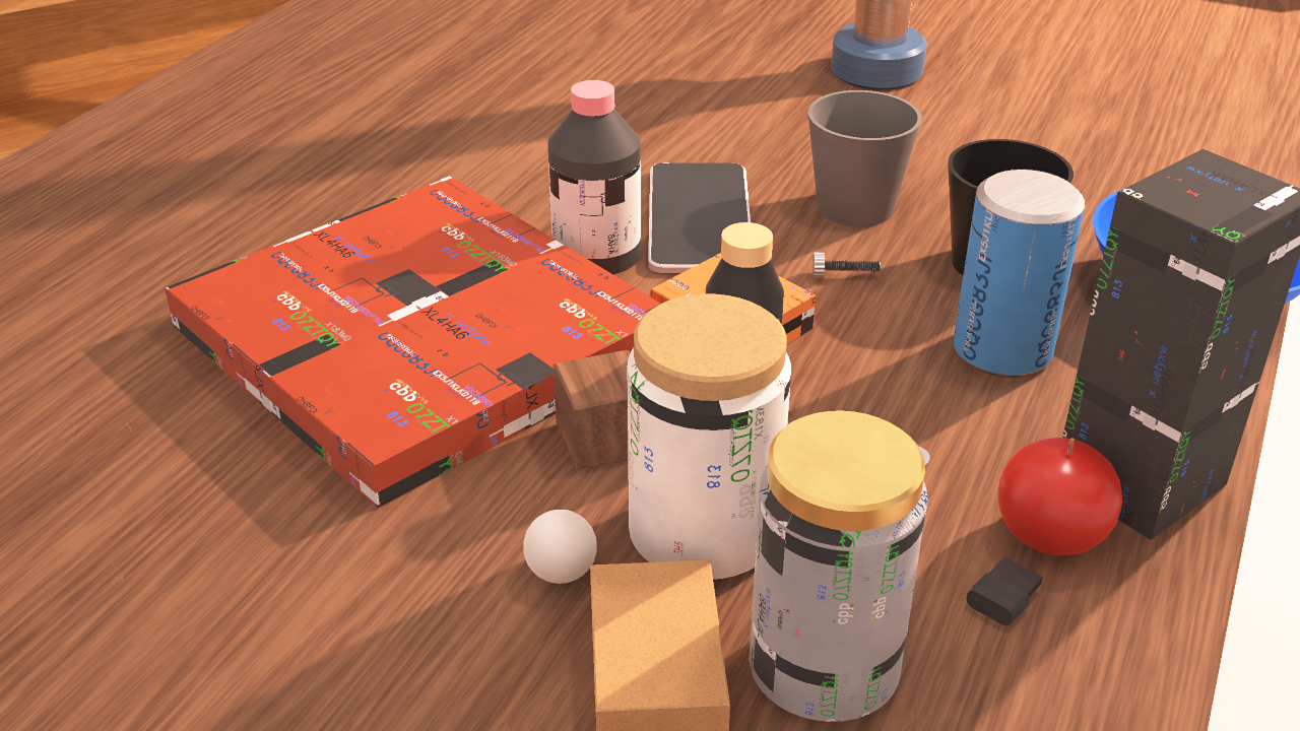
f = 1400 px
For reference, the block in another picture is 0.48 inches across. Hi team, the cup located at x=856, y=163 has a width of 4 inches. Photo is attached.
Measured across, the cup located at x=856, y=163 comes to 4 inches.
